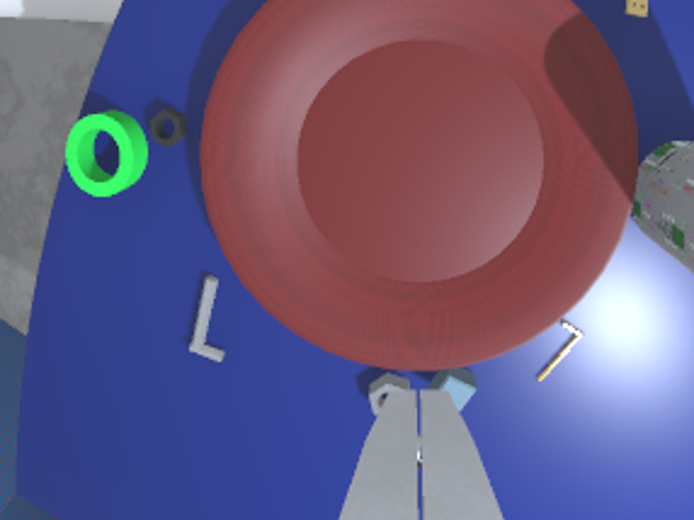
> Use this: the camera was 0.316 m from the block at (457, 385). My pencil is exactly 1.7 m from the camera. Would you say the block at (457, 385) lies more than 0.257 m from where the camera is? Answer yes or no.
Yes.
